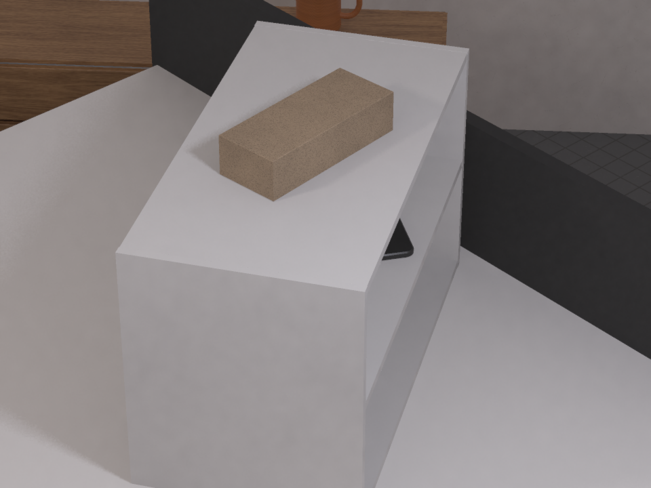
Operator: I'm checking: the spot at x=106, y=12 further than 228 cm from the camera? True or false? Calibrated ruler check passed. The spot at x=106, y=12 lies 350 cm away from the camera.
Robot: True
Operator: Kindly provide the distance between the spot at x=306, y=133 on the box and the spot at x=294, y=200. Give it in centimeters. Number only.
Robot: 7
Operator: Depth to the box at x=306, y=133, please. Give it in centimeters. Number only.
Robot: 212
